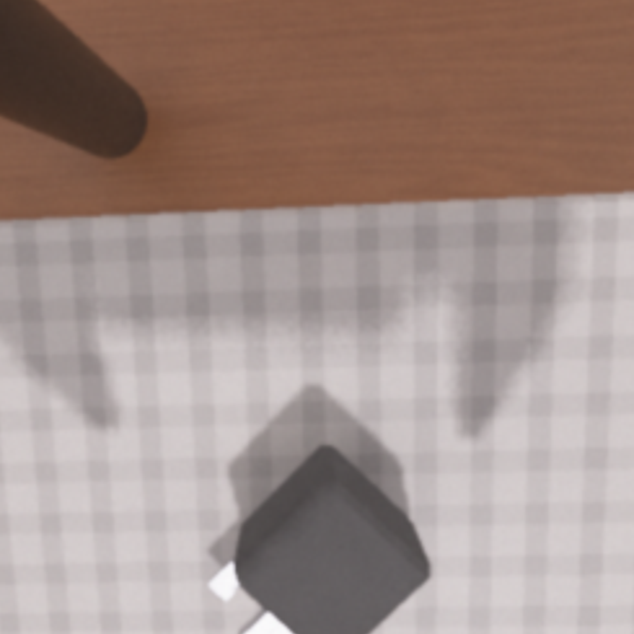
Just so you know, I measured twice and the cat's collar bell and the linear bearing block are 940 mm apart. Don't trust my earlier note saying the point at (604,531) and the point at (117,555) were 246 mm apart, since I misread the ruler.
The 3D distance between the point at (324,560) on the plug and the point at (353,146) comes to 883 mm.
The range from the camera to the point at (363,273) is 243 mm.
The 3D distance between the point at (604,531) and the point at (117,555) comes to 140 mm.
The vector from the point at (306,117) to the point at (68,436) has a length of 845 mm.
